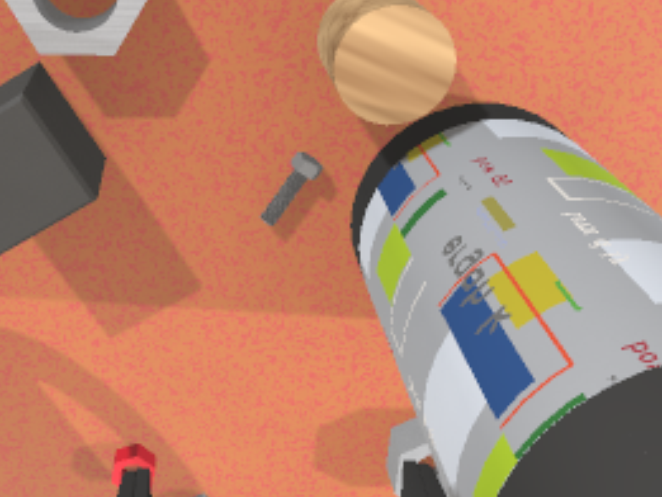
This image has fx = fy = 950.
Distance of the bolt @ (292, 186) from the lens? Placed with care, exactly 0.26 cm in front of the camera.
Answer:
I think there's been a mix-up: it looks like 0.262 m, not 0.26 cm.
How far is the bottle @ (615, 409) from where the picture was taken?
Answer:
0.147 m
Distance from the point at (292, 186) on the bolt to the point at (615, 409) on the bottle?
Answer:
0.132 m
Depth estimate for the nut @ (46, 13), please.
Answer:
0.225 m
